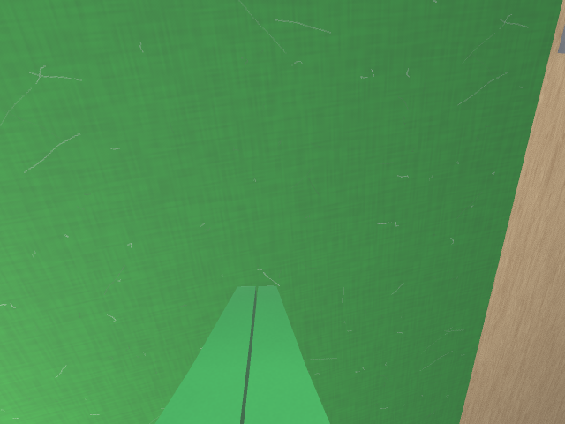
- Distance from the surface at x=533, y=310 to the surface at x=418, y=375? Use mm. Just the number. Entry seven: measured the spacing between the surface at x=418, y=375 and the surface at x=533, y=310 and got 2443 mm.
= 2443
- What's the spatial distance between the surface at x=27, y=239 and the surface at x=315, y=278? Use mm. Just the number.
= 286
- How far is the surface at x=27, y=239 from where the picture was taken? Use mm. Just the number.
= 324
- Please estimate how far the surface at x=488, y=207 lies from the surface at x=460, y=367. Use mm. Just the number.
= 290
